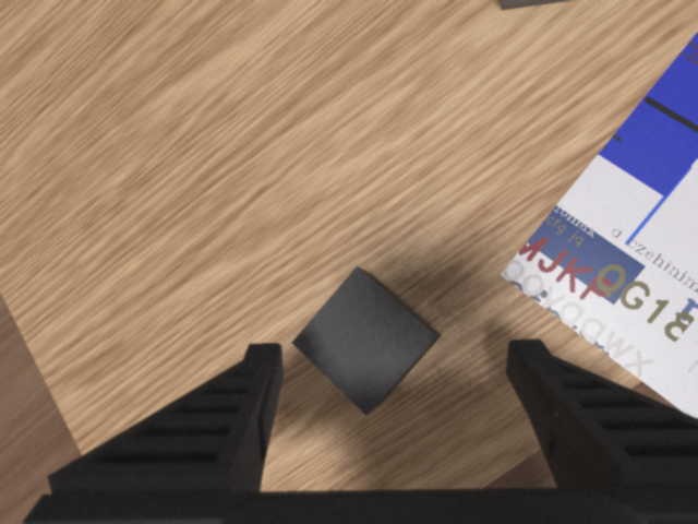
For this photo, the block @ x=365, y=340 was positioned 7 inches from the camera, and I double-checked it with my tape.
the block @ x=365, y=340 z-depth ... 7 inches.
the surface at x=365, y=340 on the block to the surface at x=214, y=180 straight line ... 4 inches.
